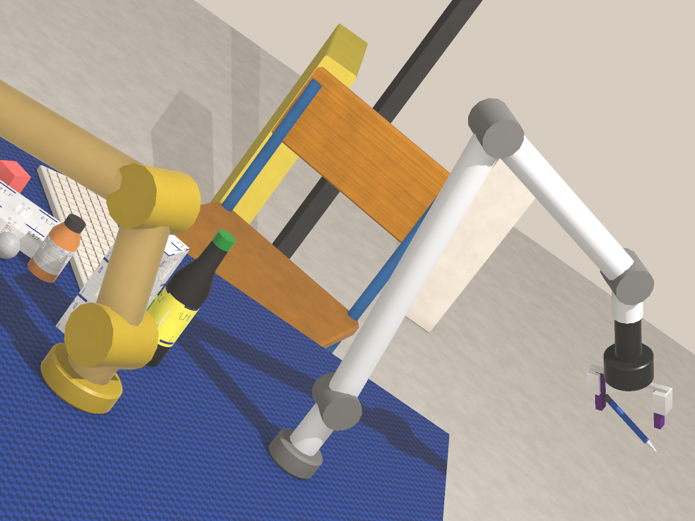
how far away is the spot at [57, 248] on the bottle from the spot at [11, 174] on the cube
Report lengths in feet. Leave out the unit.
0.7

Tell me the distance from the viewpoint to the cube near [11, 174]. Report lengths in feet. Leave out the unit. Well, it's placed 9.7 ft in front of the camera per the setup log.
9.7

